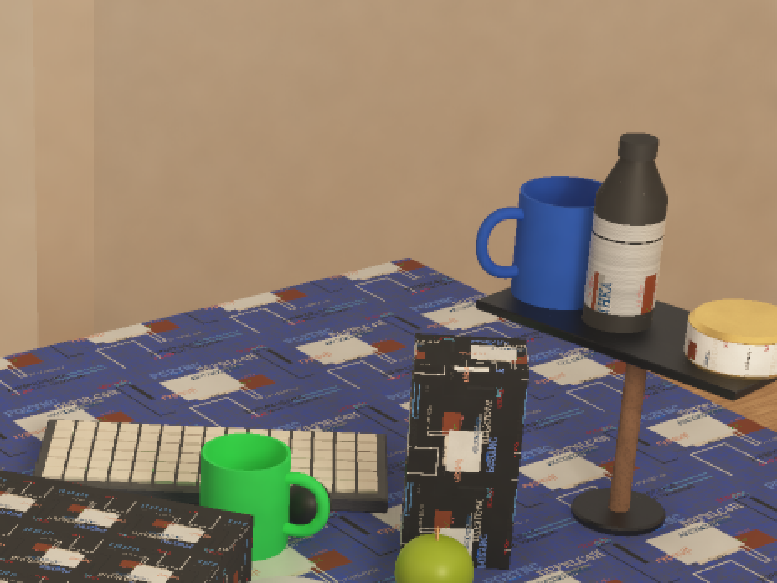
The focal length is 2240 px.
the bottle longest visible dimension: 0.16 meters
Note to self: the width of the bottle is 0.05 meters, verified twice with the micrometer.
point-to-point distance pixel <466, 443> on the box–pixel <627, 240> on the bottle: 0.19 meters
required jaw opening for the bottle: 0.05 meters
